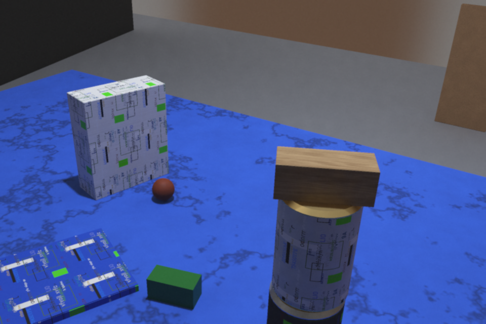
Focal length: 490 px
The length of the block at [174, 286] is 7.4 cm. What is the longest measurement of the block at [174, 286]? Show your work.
True size ≈ 7.4 cm (given)
No estimate is needed, so the answer is 7.4 cm.
